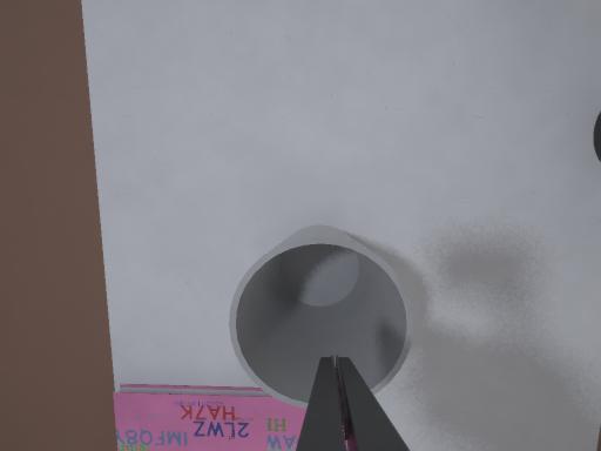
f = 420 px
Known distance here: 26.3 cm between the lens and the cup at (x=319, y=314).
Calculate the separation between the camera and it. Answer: 26.3 cm
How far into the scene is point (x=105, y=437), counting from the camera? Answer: 30.2 cm
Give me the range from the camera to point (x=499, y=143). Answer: 25.3 cm
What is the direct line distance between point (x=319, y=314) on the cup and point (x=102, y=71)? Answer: 20 cm
